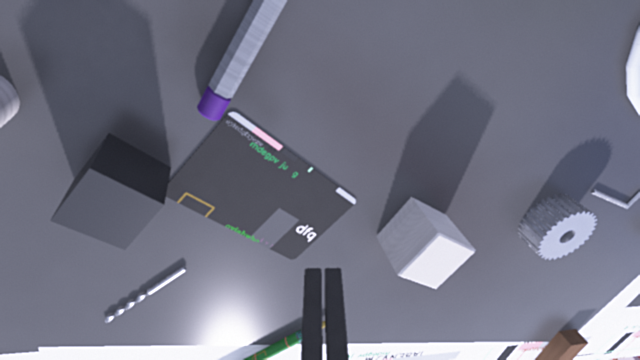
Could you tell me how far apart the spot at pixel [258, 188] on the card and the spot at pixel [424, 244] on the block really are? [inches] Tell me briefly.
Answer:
~3.6 inches
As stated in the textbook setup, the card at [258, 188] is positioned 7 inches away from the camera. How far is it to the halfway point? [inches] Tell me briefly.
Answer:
That comes to 3.5 inches.
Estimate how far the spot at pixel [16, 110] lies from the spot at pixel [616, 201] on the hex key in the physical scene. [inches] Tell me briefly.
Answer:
13.8 inches
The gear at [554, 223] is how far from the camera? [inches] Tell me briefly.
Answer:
The depth is 8.9 inches.
